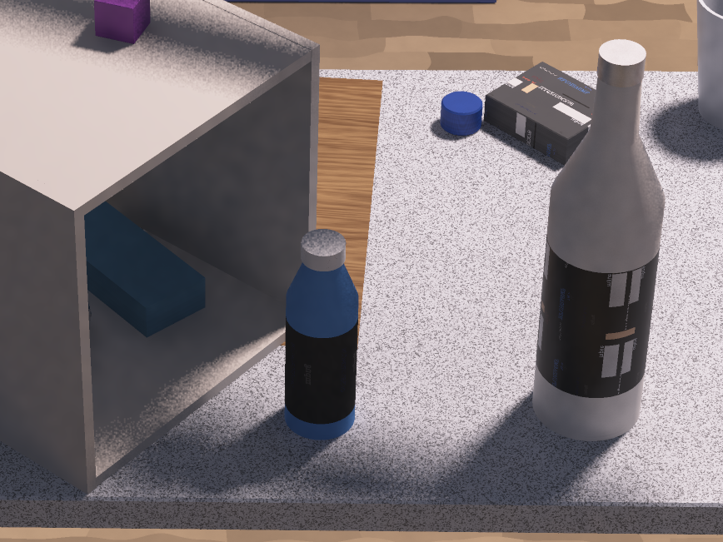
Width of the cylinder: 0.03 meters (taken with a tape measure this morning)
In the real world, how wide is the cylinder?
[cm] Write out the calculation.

True size: about 3.0 cm (from the question)
Answer: 3.0 cm
